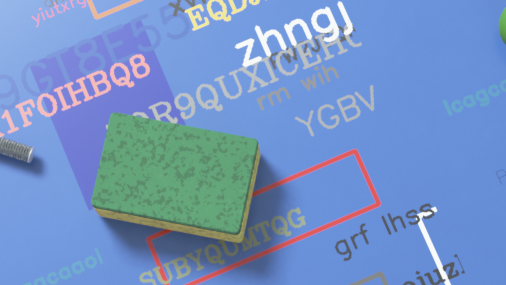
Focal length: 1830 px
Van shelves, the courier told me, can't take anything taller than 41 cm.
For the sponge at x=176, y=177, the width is 7 cm.
